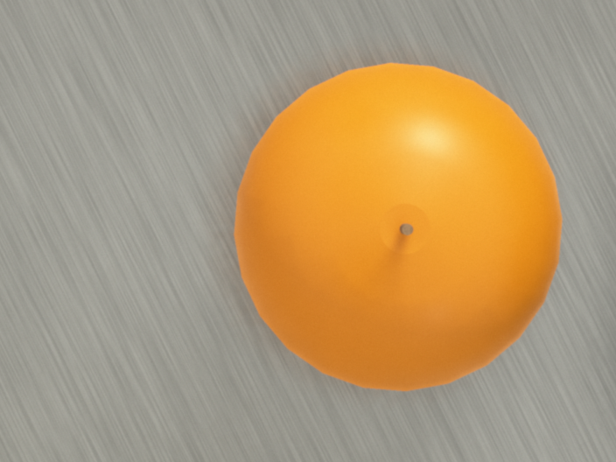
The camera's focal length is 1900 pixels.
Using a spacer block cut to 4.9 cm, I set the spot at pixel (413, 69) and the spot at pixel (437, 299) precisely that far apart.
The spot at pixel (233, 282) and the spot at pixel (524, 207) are 8.1 cm apart.
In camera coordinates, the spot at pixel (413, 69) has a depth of 37.9 cm.
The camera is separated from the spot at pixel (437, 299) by 36.1 cm.
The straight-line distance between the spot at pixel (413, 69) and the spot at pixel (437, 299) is 4.9 cm.
